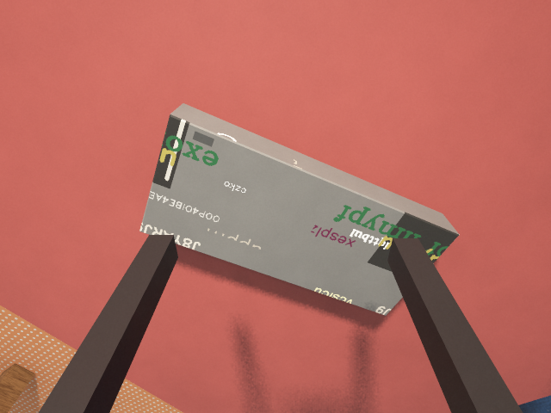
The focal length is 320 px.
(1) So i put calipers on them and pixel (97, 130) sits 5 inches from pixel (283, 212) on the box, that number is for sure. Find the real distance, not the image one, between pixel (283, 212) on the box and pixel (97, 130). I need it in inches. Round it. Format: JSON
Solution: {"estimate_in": 5}
